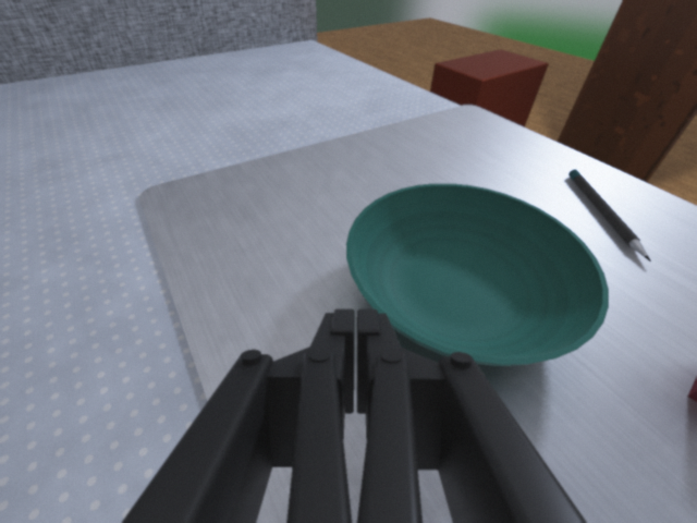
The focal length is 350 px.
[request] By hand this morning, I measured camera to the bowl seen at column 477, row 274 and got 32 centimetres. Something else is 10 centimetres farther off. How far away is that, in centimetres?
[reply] 42
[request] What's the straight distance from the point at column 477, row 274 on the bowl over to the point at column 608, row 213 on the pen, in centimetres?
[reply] 19.2
